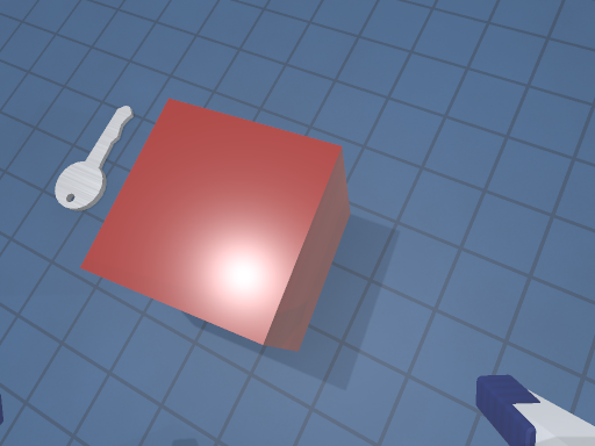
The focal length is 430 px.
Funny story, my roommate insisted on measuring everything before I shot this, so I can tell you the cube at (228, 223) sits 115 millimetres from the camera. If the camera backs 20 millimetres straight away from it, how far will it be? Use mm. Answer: Going by the figure you gave, it's 135 millimetres.
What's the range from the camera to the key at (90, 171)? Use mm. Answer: The depth is 191 millimetres.
